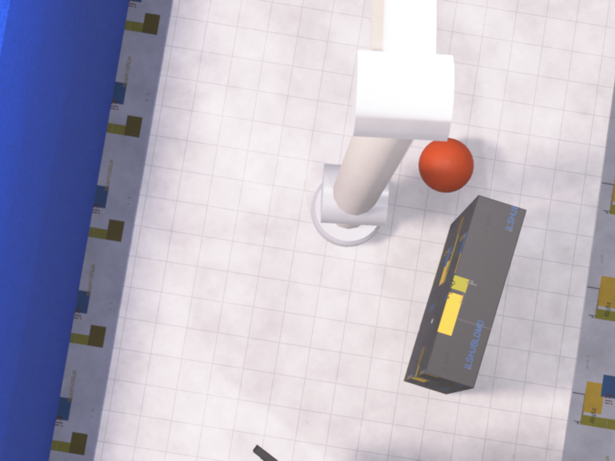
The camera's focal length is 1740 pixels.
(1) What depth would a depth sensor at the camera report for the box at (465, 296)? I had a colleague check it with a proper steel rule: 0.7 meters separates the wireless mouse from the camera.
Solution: 1.8 meters
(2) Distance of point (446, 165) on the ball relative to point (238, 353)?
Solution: 0.3 meters
